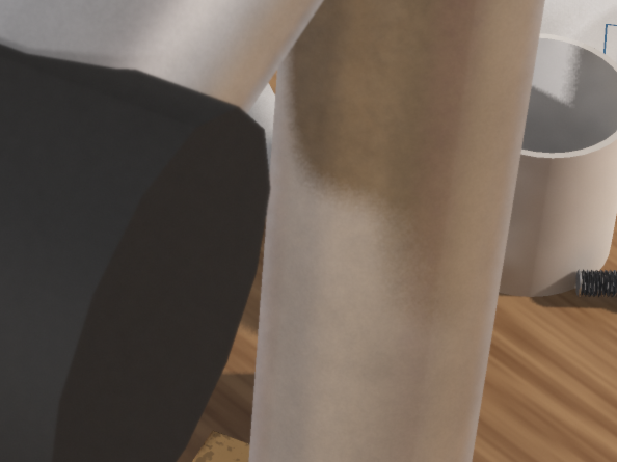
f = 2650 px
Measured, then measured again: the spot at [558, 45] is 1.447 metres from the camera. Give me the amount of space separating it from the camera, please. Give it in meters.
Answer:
1.447 metres
